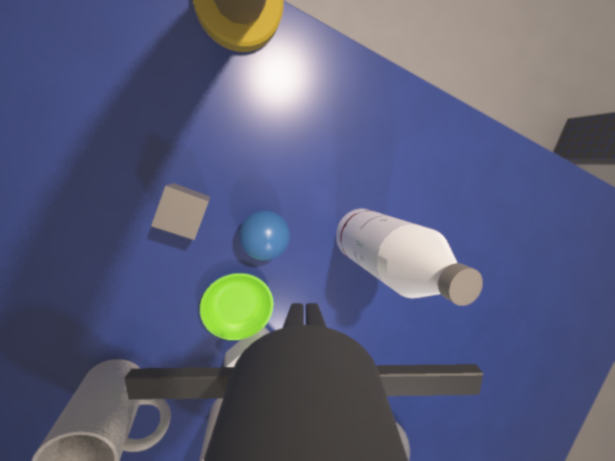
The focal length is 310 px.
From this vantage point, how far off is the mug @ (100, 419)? about 0.282 metres
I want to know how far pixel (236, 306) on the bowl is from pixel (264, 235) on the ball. about 0.118 metres
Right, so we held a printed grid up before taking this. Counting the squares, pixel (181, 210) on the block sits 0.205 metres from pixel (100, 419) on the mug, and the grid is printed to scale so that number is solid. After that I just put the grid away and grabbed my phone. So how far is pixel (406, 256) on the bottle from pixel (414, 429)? about 0.407 metres
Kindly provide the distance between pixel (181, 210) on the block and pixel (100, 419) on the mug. 0.205 metres
